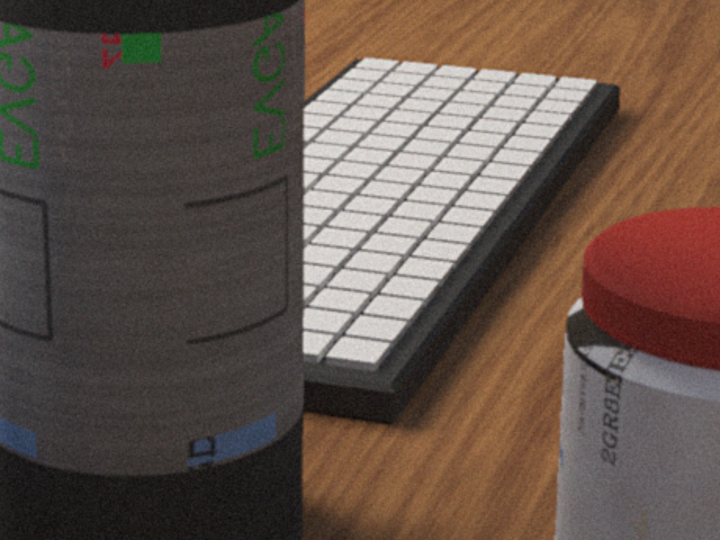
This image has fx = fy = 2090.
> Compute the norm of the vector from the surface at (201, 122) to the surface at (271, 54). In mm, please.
26 mm.
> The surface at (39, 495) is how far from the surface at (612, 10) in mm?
680 mm.
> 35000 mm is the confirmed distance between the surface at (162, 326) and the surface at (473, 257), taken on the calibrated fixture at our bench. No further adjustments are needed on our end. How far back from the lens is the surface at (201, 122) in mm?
500 mm.
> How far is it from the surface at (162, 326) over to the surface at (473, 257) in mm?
I think there's been a mix-up: it looks like 252 mm, not 35000 mm.
